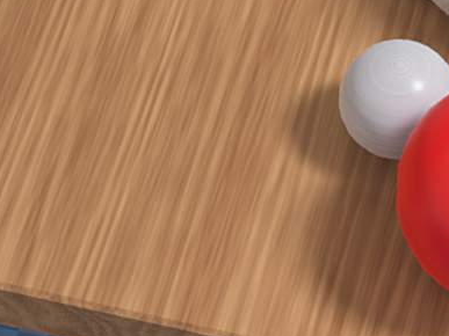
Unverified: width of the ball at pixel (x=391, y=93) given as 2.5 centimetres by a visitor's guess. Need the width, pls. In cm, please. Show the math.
Depth ≈ 89.7 cm
Opposite edges: (353, 137), (427, 46)
Apparent size = sqrt((427 - 353)^2 + (137 - 46)^2) = 117 px
Focal length ≈ 2530 px
Real size = depth * apparent size / focal length = 89.7 * 117 / 2530 = 4.1 cm
